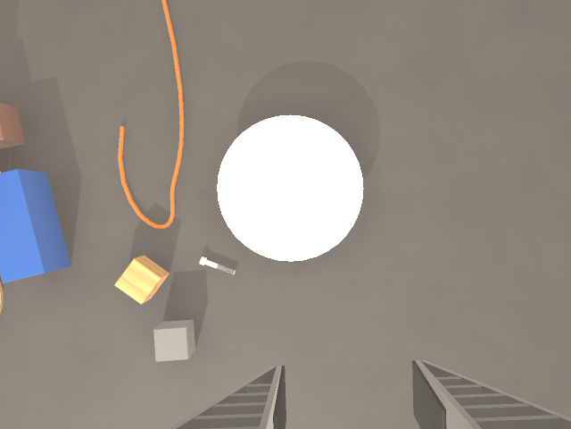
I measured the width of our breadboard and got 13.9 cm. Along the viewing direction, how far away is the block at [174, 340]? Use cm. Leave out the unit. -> 44
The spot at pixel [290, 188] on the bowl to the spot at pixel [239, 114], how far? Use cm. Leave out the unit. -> 8.7
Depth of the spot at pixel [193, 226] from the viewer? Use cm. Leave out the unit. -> 46.8
